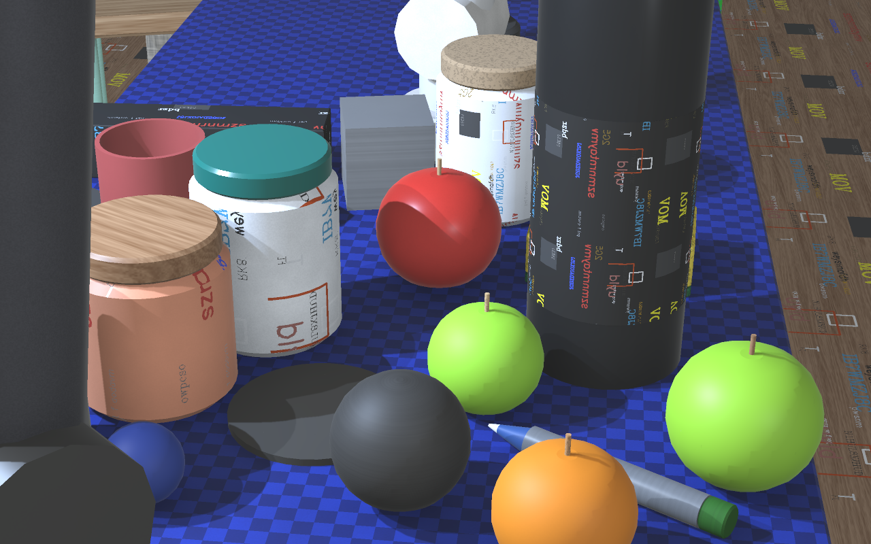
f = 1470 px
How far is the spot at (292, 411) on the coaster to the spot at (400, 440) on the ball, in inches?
I'd say 4.9 inches.
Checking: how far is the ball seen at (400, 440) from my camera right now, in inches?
The ball seen at (400, 440) sits about 26 inches away.
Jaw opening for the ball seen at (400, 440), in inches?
Approximately 2.6 inches.
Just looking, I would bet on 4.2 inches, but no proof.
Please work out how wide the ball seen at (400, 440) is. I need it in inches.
Just about 2.6 inches.
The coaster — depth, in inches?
About 30.2 inches from the camera.
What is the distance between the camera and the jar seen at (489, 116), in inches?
36.9 inches or so.
